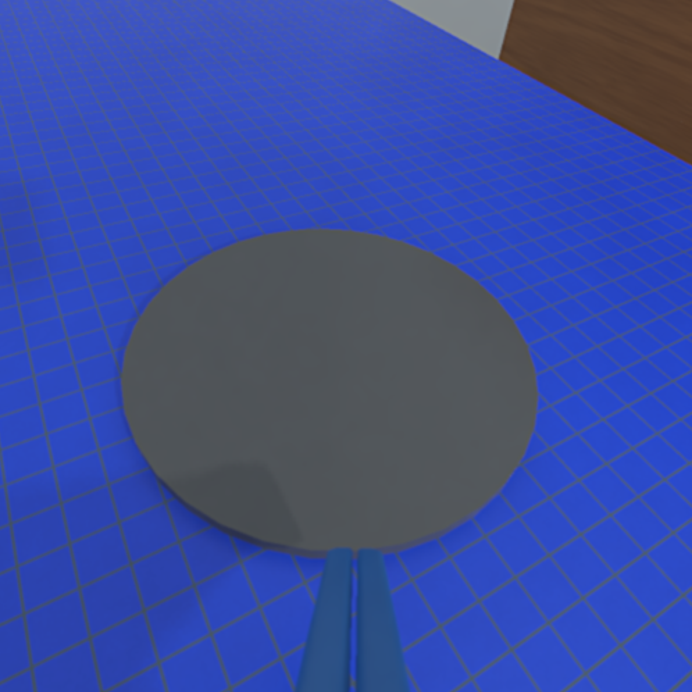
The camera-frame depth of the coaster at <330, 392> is 0.13 metres.
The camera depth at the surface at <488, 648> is 0.1 metres.
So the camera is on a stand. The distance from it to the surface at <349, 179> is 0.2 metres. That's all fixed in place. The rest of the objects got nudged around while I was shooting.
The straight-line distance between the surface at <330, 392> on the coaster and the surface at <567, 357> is 0.07 metres.
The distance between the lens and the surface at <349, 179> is 0.2 metres.
